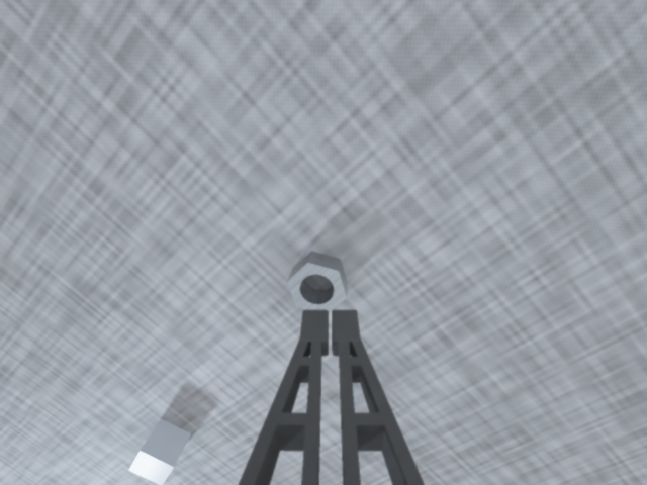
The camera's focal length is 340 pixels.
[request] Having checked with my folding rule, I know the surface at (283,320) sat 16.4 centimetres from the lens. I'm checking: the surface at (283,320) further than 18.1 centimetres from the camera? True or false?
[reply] false
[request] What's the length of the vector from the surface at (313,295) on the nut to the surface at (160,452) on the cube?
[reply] ~13 centimetres
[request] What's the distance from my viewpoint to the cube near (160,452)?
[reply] ~18.7 centimetres
